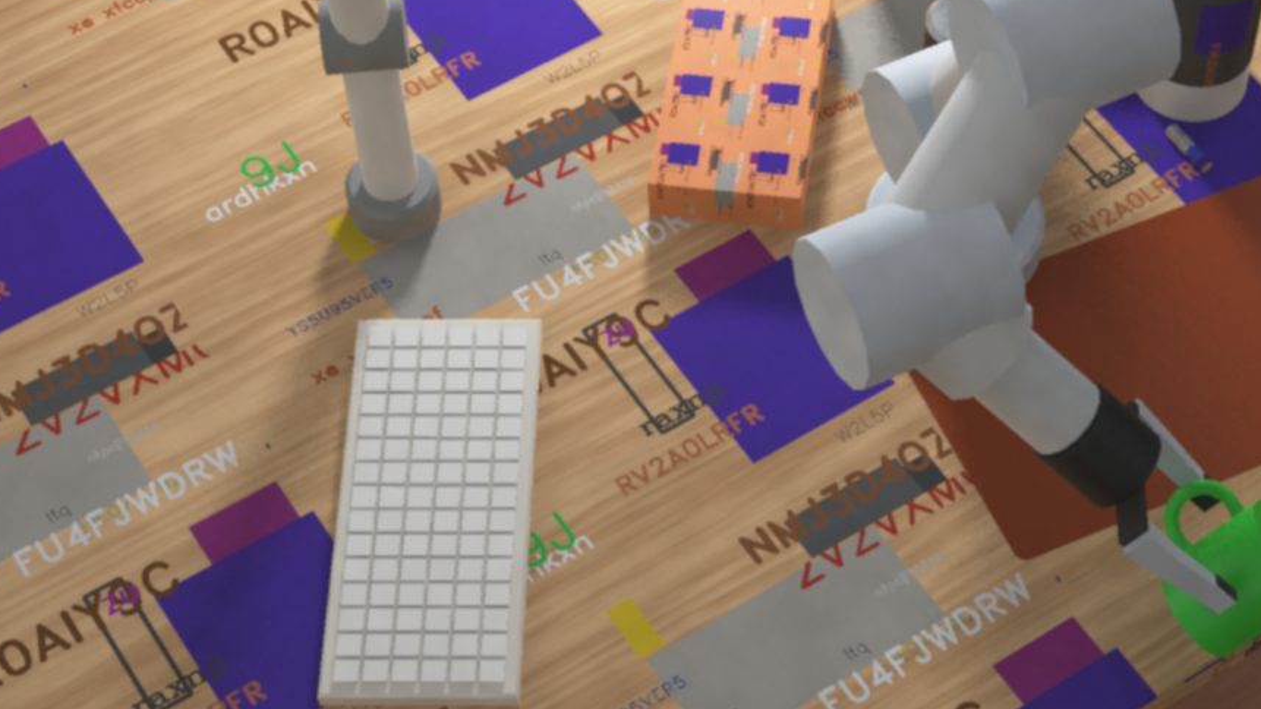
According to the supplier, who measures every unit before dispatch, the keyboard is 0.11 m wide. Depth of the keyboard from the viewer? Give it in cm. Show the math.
Actual span ≈ 11.0 cm (your figure)
Edge pixels: (338, 507), (530, 518)
Span in the image = sqrt((530 - 338)^2 + (518 - 507)^2) = 192 px
Focal length ≈ 2790 px
Distance from the camera = focal length * actual span / span in the image = 2790 * 11.0 / 192 = 159.8 cm
